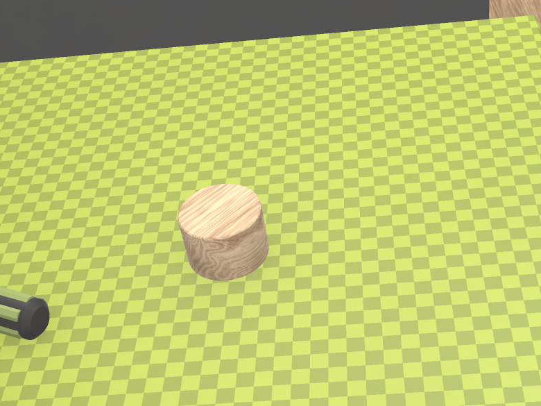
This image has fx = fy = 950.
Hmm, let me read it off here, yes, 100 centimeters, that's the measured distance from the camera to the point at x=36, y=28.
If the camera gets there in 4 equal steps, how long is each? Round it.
25 centimeters
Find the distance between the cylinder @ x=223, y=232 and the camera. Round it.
About 45 centimeters
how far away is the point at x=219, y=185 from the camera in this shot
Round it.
About 48 centimeters
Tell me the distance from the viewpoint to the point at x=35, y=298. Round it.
About 45 centimeters
